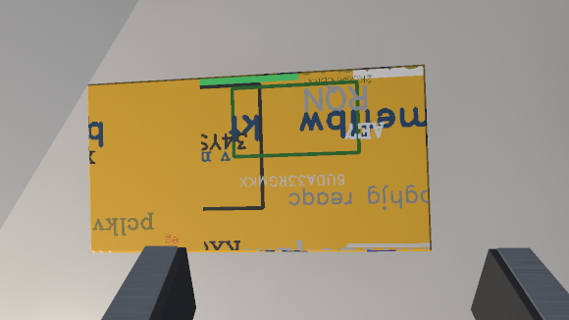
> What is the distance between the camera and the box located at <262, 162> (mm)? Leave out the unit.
142
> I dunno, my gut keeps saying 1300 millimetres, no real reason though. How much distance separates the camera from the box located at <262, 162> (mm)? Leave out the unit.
142
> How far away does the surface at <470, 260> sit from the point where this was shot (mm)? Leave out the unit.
194
